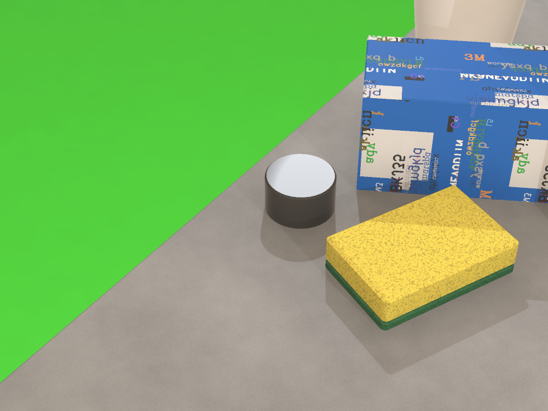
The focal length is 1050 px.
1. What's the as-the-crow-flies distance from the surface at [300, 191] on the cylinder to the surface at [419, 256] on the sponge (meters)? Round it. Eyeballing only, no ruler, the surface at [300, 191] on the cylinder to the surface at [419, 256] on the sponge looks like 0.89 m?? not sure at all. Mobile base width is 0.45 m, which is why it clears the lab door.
0.08
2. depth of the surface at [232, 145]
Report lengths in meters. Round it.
2.2
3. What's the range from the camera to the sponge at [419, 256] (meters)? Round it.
0.58
